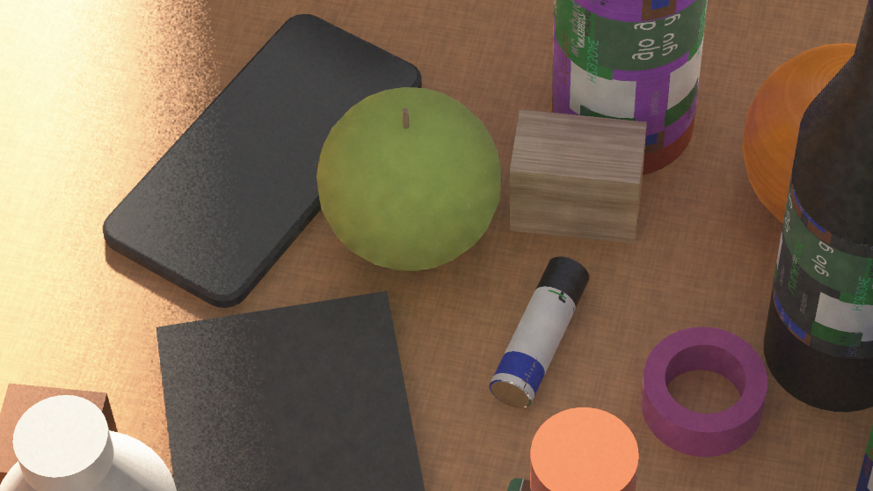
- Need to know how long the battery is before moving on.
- 6.7 cm
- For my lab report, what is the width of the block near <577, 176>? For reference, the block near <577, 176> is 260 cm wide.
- About 5.4 cm, going by the photo. Is 260 cm a typo?
